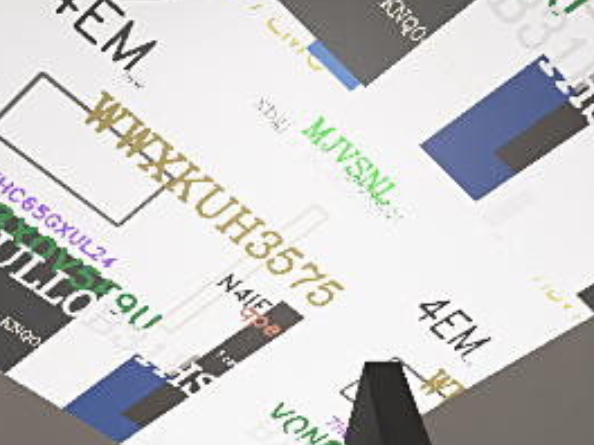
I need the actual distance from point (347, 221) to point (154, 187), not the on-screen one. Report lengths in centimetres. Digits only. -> 10.7
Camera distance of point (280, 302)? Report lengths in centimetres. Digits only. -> 52.1
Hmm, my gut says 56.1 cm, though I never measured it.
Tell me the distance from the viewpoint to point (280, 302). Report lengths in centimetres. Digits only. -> 52.1
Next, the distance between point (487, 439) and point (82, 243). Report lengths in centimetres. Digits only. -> 125.3
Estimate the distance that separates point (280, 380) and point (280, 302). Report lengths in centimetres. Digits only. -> 6.7
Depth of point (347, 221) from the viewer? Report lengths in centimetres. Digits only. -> 49
